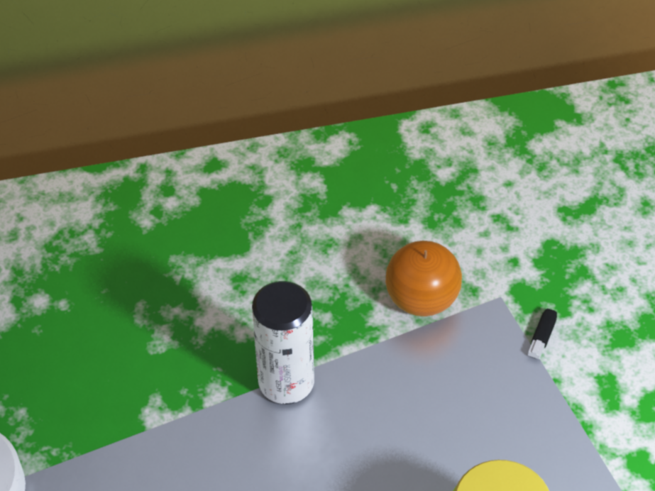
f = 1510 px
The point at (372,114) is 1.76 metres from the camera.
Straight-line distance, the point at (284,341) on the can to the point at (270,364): 0.04 metres.
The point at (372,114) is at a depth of 1.76 metres.
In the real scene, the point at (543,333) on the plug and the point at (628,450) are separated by 0.14 metres, point to point.
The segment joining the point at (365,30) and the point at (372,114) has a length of 0.14 metres.
